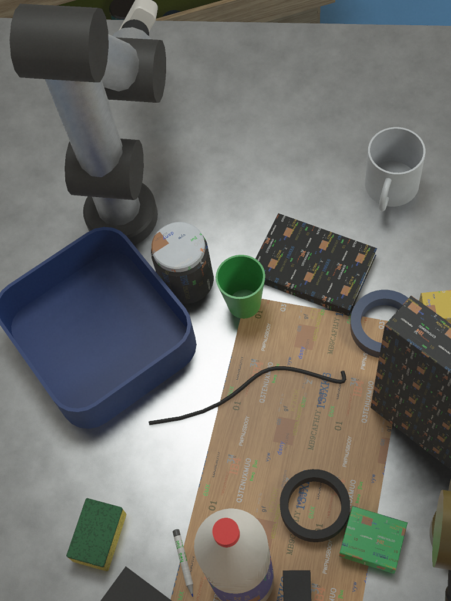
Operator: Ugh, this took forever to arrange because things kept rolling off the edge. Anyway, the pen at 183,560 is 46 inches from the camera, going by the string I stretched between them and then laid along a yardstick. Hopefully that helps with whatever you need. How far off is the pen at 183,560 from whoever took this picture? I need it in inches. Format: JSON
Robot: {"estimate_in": 46}
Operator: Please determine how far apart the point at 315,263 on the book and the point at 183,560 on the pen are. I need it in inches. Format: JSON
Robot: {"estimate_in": 17.1}
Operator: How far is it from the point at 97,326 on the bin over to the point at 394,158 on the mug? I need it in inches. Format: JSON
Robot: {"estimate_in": 19.4}
